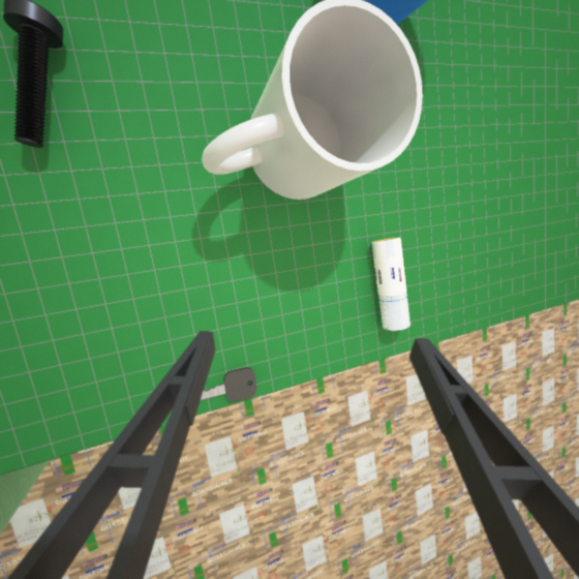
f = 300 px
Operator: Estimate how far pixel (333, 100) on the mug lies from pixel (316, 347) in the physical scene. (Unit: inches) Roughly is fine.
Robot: about 7 inches
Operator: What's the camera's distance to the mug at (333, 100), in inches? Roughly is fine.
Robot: about 8 inches
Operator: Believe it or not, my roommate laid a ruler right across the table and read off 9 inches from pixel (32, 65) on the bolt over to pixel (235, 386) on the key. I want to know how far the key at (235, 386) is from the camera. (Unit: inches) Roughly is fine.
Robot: about 9 inches
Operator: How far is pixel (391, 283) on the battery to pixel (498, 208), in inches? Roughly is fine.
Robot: about 6 inches
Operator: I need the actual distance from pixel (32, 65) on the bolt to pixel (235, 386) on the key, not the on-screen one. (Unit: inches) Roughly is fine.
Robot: 9 inches
